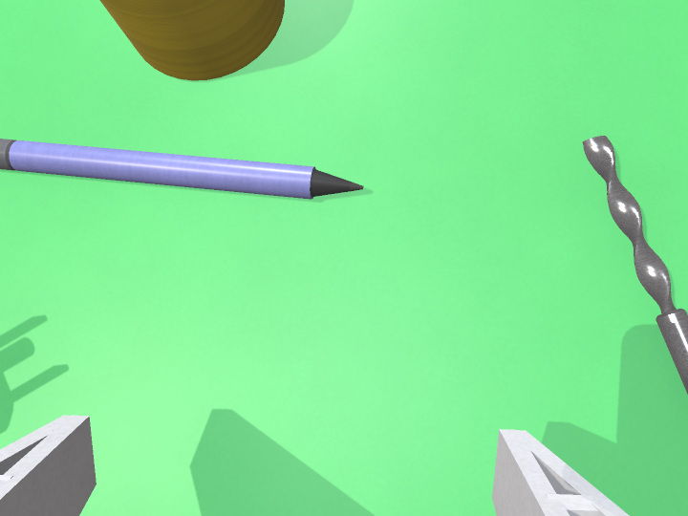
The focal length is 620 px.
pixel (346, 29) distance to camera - 6 inches.
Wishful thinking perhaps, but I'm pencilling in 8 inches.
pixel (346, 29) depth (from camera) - 6 inches.
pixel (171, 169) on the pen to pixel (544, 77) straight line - 3 inches.
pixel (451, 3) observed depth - 6 inches.
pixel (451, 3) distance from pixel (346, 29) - 1 inch.
